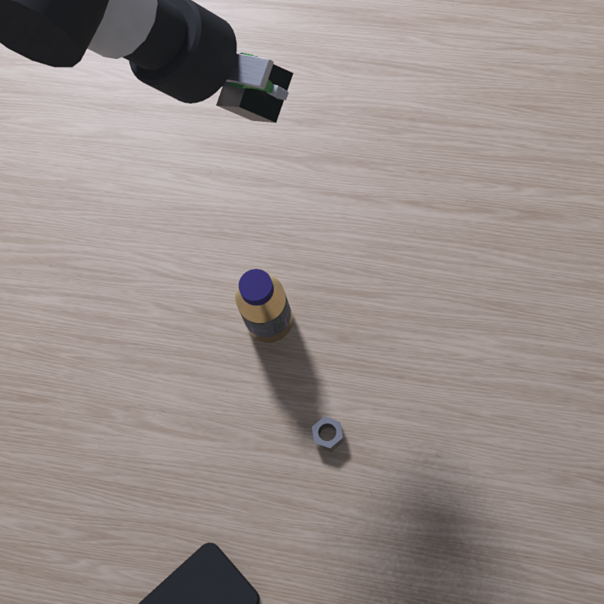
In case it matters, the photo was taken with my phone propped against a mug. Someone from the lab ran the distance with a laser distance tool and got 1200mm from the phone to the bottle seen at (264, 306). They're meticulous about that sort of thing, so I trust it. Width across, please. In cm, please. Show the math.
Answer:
Depth ≈ 120.0 cm (your figure)
Opposite edges: (241, 314), (285, 295)
Size in the image = √((285 - 241)² + (314 - 295)²) = 48 px
Focal length ≈ 1320 px
Real size = depth × size in the image / focal length = 120.0 × 48 / 1320 = 4.4 cm
